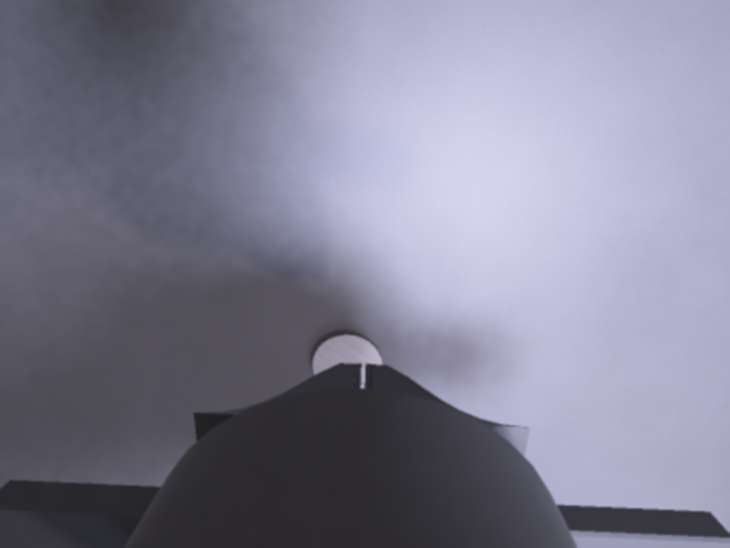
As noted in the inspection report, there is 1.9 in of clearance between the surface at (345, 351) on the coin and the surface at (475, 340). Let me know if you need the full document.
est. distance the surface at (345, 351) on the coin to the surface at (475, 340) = 1.9 in
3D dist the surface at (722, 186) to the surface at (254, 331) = 6.5 in
